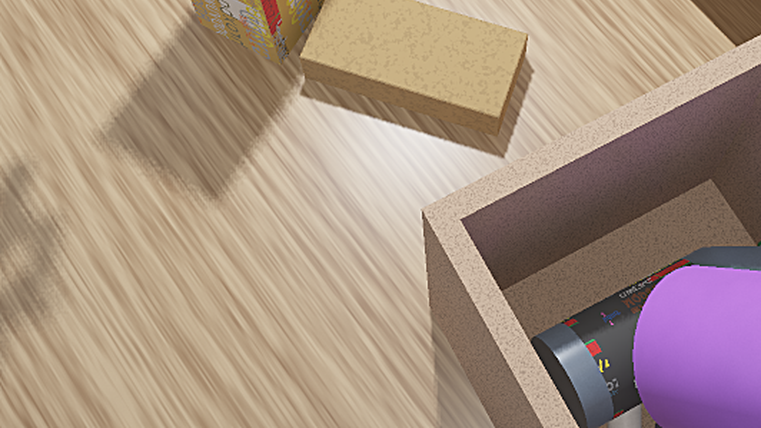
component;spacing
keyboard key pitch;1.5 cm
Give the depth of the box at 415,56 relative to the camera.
approx. 70 cm
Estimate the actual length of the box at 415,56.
approx. 13 cm
